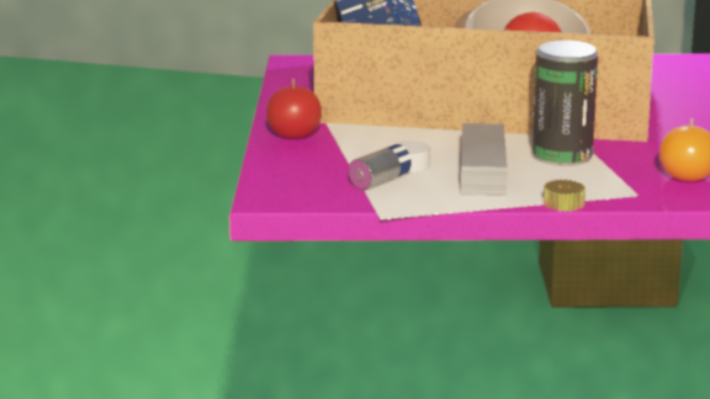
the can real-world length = 0.13 m.
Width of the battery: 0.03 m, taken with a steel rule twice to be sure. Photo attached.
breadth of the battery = 0.03 m.
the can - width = 0.06 m.
